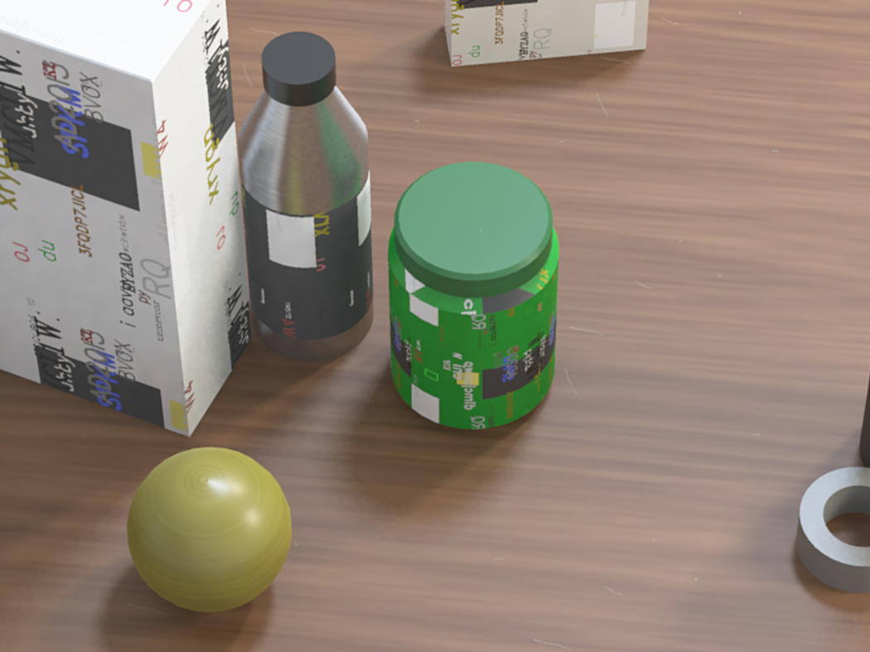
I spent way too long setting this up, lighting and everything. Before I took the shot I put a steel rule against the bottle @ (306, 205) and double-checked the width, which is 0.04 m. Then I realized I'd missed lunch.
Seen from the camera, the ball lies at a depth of 0.97 m.
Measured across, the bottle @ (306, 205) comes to 0.04 m.
